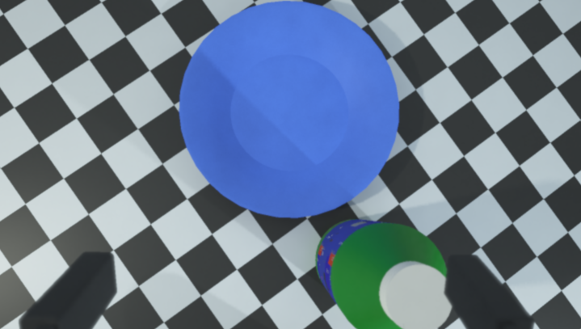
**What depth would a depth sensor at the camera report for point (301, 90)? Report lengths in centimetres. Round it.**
37 centimetres

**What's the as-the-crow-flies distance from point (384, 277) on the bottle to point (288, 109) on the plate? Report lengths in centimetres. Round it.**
18 centimetres

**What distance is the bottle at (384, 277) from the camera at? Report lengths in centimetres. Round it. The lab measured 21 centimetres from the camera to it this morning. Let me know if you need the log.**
21 centimetres

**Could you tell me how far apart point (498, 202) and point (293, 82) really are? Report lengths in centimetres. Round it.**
19 centimetres

